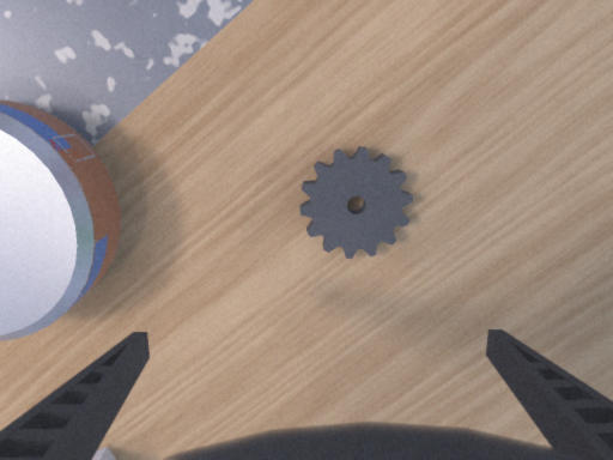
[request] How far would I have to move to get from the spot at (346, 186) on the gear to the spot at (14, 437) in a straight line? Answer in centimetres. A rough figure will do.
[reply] Estimated: 13 cm.
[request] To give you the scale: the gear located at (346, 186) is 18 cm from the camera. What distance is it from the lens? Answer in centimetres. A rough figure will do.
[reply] 18 cm.
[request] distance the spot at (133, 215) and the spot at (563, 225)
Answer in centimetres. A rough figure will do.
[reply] I get 17 cm.
